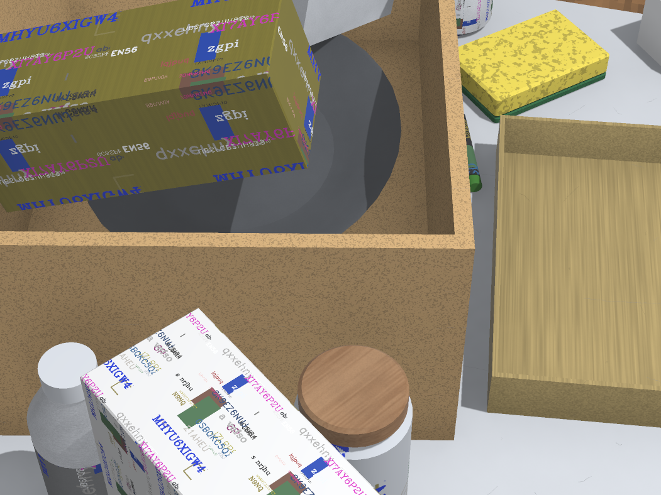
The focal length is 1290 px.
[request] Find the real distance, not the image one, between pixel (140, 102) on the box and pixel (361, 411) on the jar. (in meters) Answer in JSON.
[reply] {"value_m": 0.21}
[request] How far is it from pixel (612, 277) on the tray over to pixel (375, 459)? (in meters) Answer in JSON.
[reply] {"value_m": 0.3}
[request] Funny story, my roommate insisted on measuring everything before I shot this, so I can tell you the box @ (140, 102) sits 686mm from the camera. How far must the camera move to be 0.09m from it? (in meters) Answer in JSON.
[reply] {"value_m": 0.596}
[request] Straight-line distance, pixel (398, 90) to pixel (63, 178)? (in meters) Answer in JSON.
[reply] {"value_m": 0.335}
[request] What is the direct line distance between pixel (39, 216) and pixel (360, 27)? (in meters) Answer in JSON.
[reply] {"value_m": 0.301}
